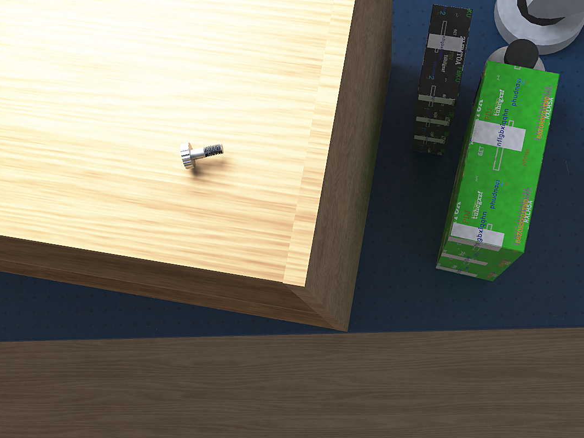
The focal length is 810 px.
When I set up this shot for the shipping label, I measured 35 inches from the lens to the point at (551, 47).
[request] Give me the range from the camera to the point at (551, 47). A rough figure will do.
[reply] From what you told me, 35 inches.
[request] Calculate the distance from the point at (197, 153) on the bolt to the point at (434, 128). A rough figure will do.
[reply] It comes to 17 inches.
